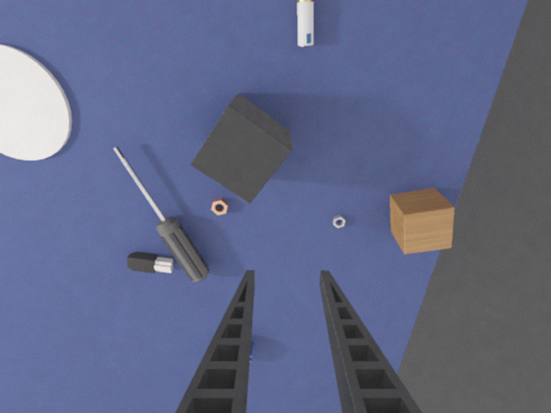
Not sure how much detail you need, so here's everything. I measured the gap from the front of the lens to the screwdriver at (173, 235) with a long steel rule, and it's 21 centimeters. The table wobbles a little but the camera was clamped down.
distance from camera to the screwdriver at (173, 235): 21 centimeters
